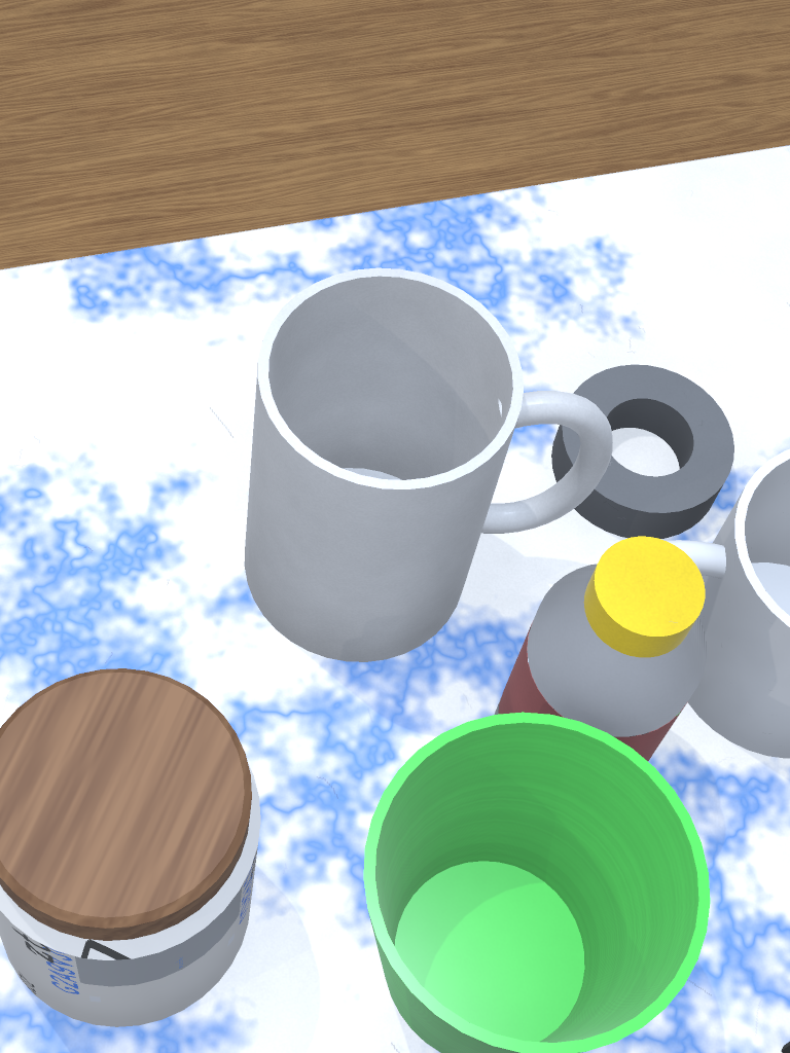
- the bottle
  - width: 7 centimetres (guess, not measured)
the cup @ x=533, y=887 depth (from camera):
50.6 centimetres
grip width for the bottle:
4.9 centimetres
